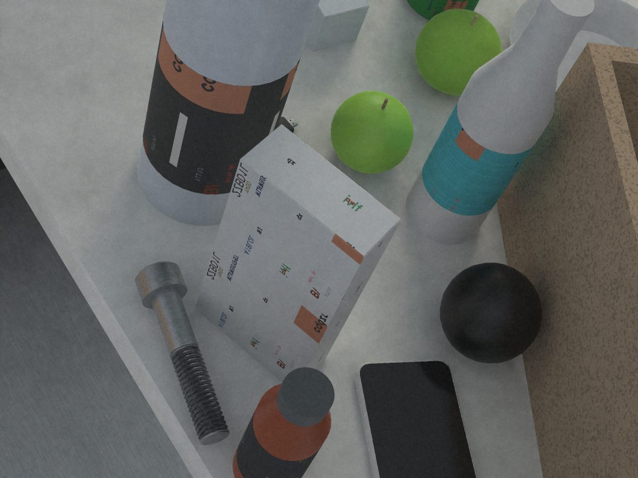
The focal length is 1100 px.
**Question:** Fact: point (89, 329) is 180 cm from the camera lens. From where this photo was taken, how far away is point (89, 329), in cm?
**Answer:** 180 cm.

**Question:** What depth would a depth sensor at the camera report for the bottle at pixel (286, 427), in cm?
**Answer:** 70.3 cm.

